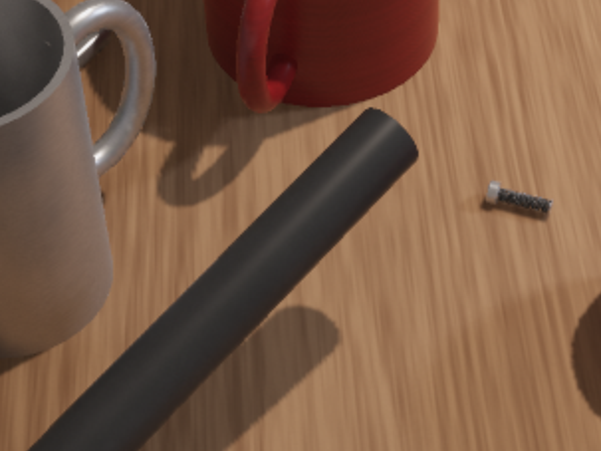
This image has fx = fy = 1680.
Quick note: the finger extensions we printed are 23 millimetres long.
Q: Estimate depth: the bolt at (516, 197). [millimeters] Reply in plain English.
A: 567 millimetres, roughly.
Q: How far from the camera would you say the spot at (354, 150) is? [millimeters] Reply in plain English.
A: Somewhere near 491 millimetres.
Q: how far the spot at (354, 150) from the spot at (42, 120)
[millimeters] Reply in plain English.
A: Roughly 91 millimetres in a straight line.
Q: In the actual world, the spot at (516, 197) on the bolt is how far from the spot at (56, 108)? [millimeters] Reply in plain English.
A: approx 171 millimetres
